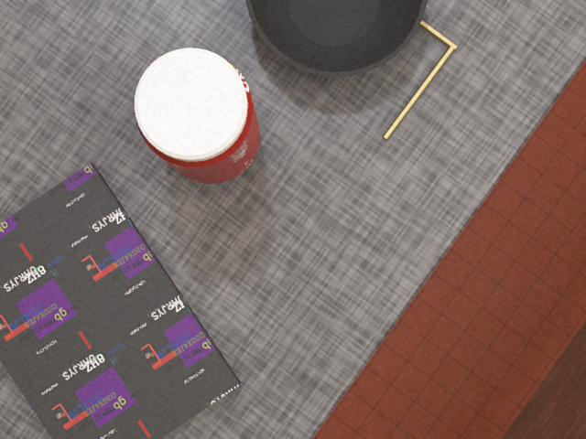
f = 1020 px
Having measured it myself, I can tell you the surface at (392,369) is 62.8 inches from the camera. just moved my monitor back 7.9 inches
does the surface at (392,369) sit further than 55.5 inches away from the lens yes
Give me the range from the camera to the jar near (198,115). around 24.5 inches
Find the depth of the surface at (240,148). around 25.9 inches
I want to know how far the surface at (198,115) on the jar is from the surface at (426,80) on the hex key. around 9.4 inches
